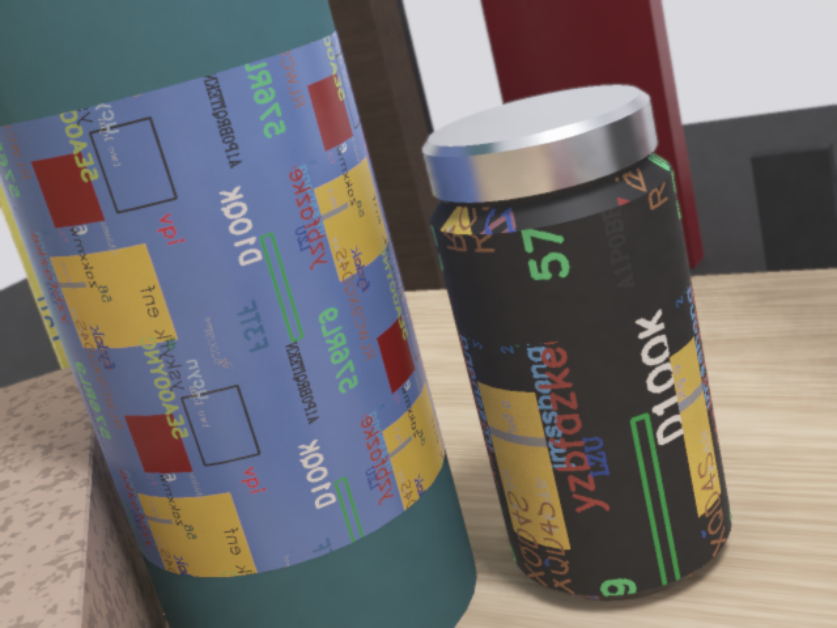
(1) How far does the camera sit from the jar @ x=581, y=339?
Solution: I'd estimate 0.249 m.
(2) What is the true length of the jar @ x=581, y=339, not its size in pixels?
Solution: Roughly 0.131 m at its longest.
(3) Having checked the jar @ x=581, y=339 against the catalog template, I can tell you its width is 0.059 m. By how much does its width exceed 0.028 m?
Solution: It works out to 0.031 m.
